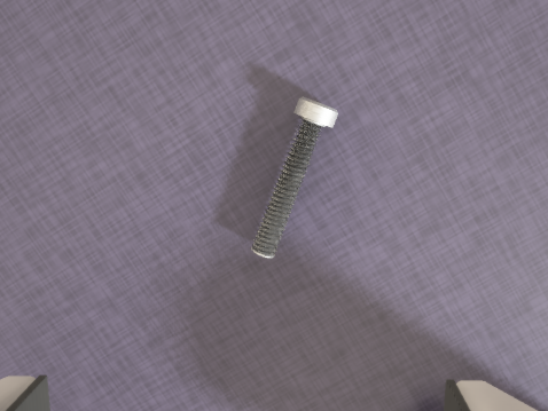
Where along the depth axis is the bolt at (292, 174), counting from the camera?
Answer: Roughly 0.233 m.
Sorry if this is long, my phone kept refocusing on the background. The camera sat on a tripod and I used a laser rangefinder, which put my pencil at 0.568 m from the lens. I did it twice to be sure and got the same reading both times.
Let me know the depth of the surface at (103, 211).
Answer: It's roughly 0.257 m from the lens.
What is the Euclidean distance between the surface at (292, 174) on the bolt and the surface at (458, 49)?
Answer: About 0.093 m, straight-line.
